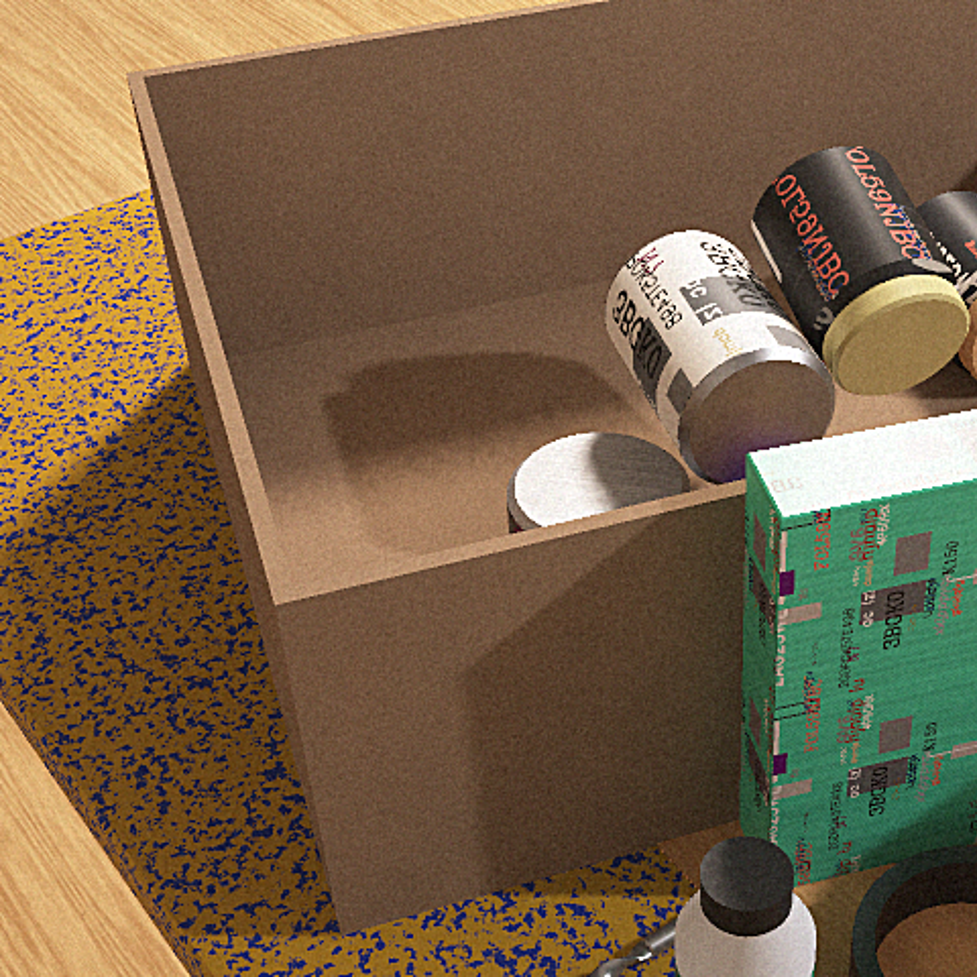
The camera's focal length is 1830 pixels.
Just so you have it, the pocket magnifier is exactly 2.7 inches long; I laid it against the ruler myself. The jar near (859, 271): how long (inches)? 4.4 inches.
